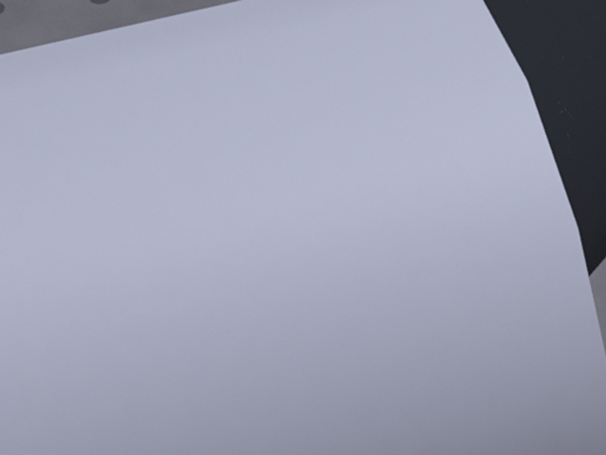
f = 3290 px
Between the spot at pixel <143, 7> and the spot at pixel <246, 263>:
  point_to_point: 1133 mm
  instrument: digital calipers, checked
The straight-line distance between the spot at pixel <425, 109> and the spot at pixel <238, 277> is 34 mm.
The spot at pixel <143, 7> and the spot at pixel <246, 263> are 1133 mm apart.
